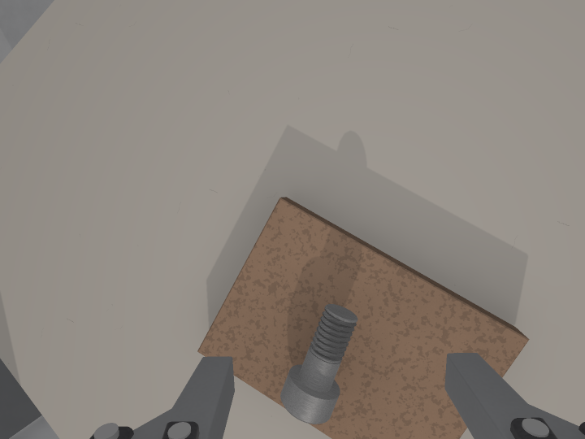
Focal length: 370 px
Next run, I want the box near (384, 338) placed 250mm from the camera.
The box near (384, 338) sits 221mm from the camera.
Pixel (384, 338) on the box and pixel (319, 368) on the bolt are 45mm apart.
